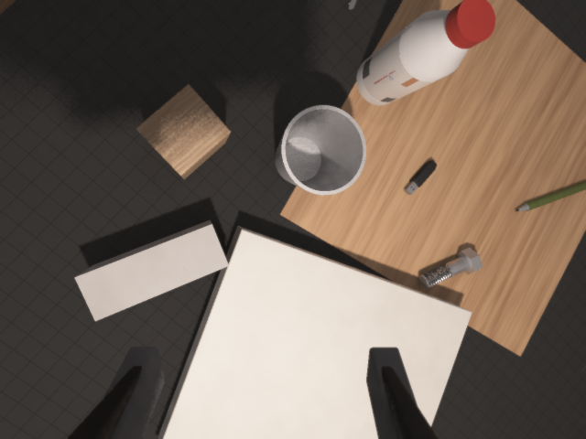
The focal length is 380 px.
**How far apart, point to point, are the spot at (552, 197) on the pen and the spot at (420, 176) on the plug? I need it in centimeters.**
17.5 centimeters

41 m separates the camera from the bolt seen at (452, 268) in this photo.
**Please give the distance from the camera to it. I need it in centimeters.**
I think there's been a mix-up: it looks like 41 centimeters, not 41 m.

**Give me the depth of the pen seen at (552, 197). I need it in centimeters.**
Depth: 44.8 centimeters.

